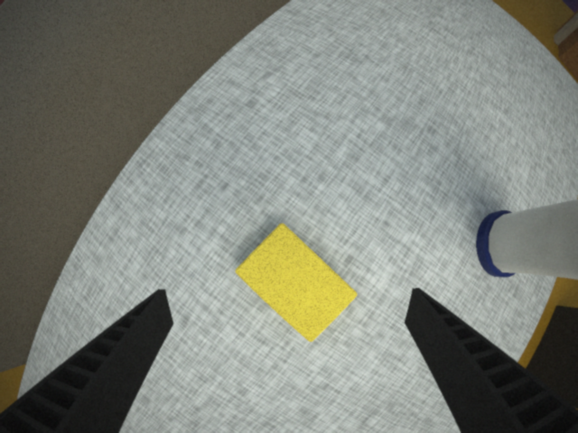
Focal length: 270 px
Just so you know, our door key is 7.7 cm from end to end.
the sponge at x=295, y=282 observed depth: 26 cm
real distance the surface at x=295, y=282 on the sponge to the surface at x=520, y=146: 41 cm
